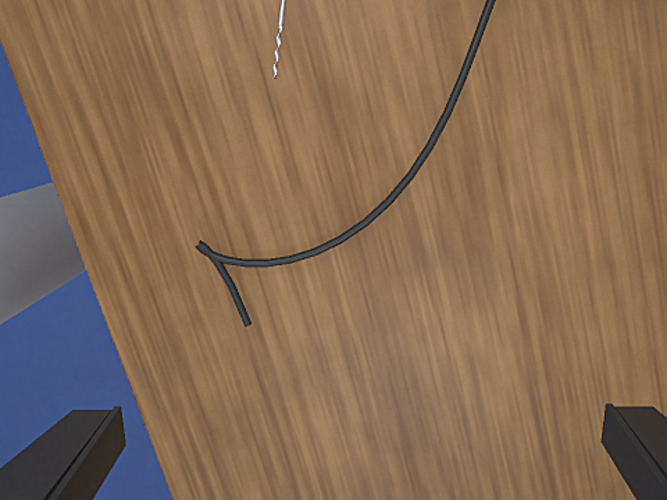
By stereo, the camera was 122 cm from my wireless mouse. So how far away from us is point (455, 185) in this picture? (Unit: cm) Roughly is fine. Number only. 38
